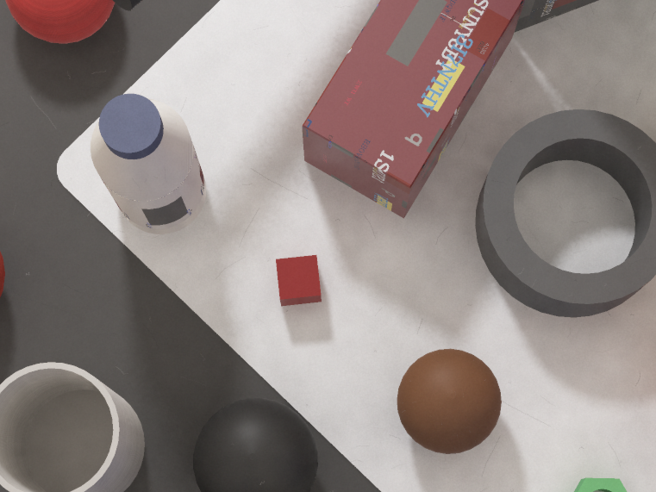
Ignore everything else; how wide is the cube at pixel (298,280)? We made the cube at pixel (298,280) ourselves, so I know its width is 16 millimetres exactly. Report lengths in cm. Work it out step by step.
Physical span = 1.6 cm, as given
There's nothing to calculate: the width is 1.6 cm.
